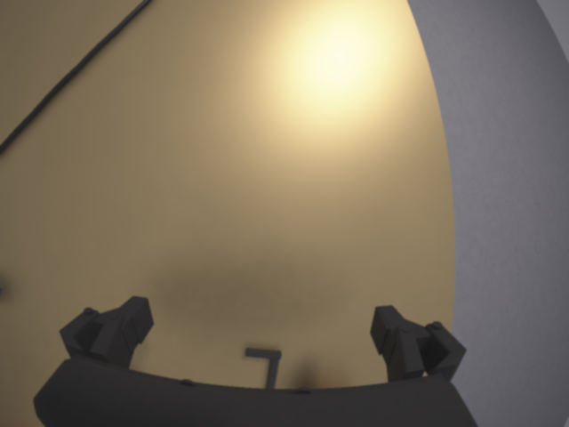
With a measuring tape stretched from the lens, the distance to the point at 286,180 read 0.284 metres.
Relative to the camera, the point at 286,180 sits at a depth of 0.284 metres.
